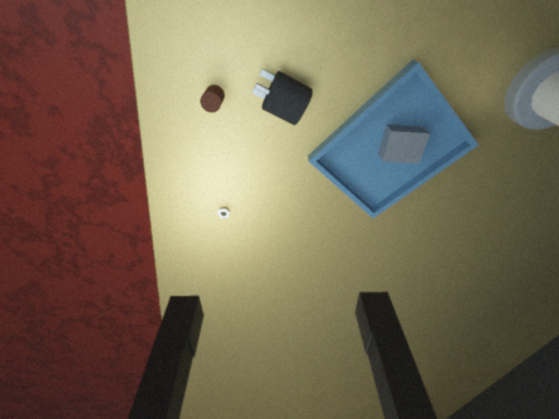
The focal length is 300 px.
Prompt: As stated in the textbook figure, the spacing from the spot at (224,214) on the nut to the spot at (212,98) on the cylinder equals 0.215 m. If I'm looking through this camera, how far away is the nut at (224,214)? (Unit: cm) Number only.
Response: 53.7

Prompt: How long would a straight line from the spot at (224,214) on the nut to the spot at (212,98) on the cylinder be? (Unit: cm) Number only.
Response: 21.5

